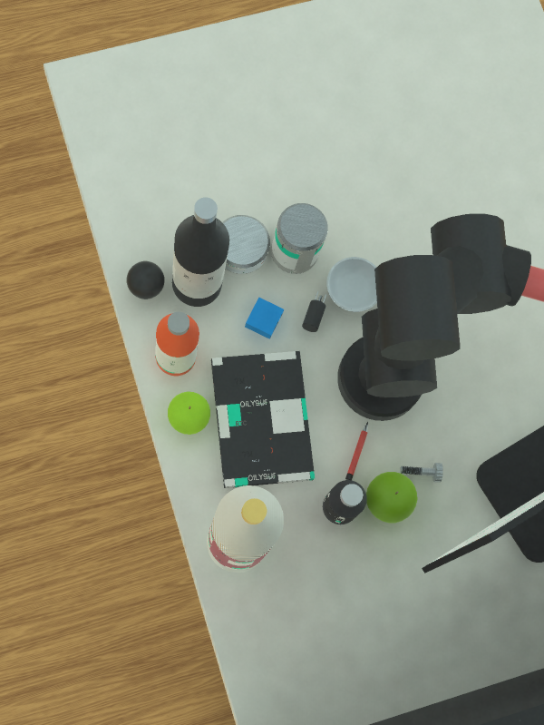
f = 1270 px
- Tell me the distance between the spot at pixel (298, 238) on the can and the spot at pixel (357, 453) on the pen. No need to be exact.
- 0.3 m
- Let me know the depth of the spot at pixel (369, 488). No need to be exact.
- 1.8 m
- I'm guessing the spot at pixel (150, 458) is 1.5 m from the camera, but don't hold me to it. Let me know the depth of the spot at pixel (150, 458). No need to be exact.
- 2.6 m
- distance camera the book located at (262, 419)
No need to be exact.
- 1.9 m
